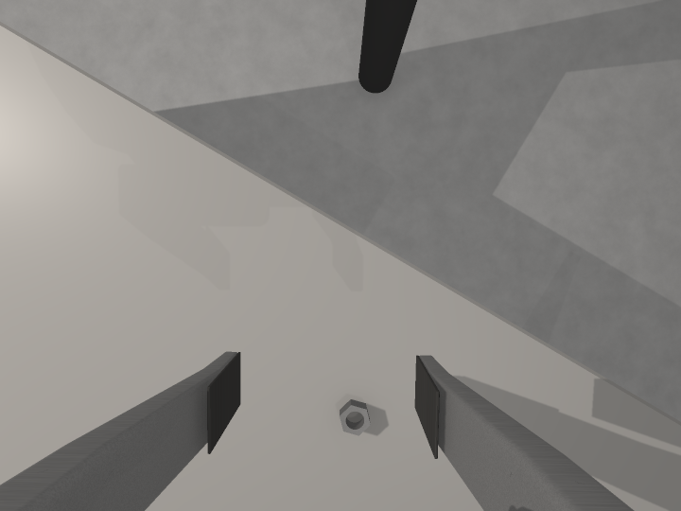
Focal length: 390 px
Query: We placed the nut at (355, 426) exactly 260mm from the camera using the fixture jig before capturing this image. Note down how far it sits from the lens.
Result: 260mm
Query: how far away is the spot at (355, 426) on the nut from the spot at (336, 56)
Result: Around 1169mm
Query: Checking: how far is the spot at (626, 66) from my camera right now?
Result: Around 1179mm
